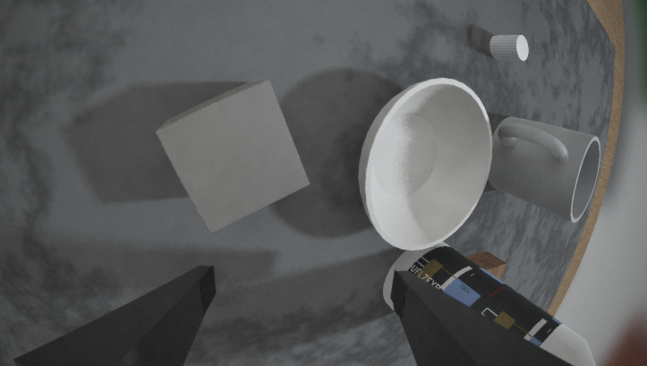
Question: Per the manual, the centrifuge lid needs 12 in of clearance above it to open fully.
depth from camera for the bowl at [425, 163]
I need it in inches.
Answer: 7.6

